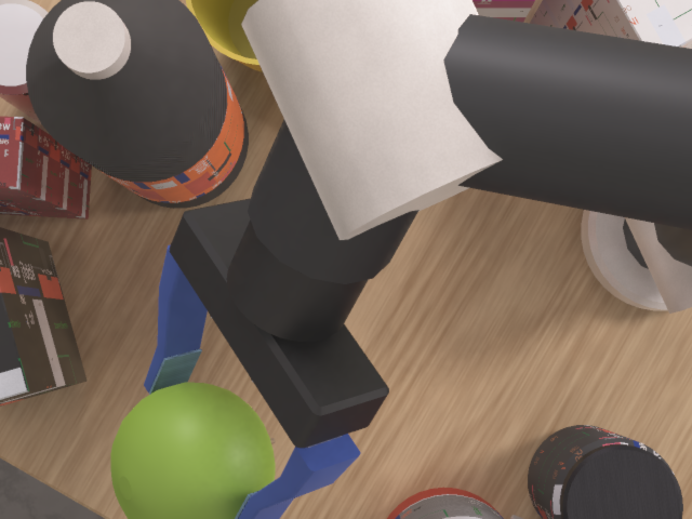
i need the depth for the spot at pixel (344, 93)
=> Estimated at 45.8cm.
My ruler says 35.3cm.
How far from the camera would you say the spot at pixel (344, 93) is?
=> The depth is 35.3cm.
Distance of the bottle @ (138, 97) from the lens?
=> Depth: 48.9cm.
